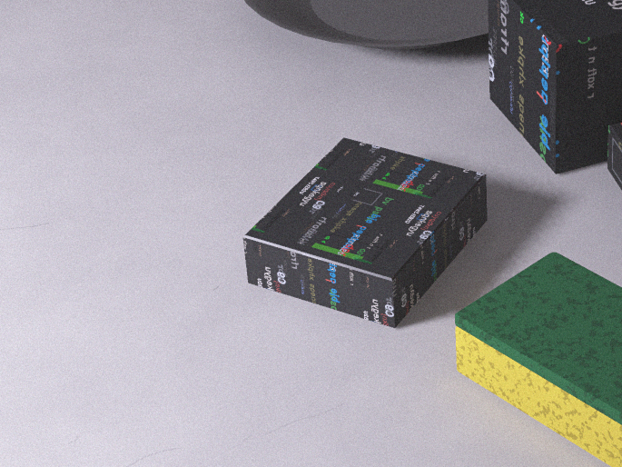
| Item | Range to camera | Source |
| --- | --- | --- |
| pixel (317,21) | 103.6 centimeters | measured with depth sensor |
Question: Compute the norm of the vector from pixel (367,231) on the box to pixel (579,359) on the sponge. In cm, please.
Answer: 13.2

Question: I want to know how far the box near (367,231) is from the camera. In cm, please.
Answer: 83.4

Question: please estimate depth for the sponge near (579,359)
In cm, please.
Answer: 74.5

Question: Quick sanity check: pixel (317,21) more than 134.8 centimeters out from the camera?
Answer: no

